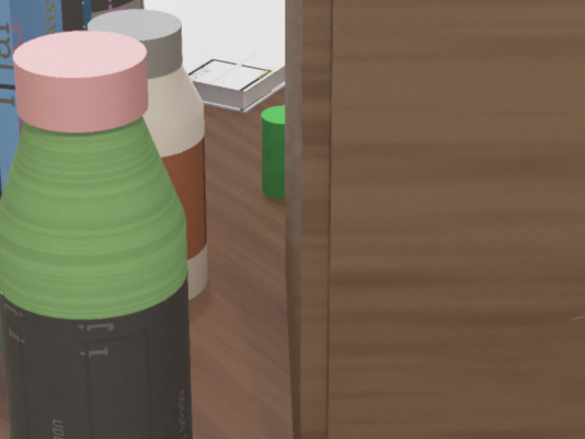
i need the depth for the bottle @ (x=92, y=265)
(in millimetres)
377
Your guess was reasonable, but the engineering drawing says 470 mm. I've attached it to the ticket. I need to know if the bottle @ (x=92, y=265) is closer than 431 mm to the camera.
No.
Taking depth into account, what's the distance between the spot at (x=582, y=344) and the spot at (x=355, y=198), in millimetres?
83
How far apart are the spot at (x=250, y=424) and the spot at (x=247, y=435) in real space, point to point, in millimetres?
7
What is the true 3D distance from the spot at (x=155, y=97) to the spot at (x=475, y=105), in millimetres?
227
